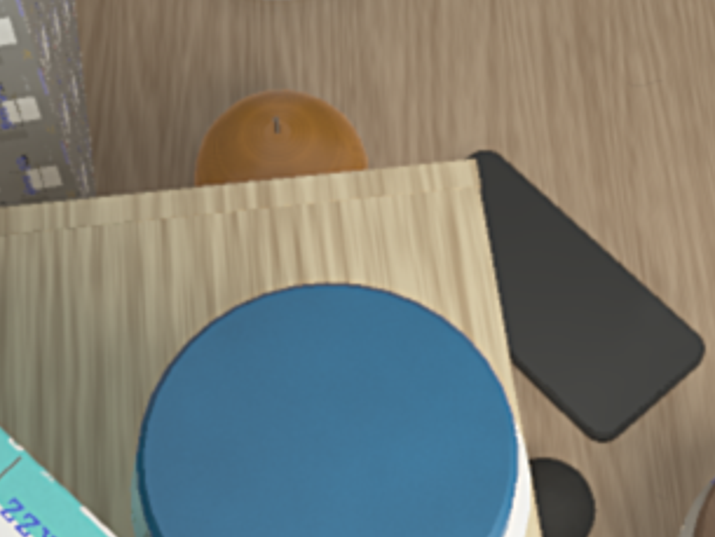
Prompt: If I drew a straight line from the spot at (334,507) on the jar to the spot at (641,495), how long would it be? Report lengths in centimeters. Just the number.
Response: 40

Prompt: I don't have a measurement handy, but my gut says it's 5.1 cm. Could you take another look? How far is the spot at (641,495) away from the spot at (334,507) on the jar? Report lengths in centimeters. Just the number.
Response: 40

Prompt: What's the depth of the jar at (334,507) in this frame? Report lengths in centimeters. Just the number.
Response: 34.3

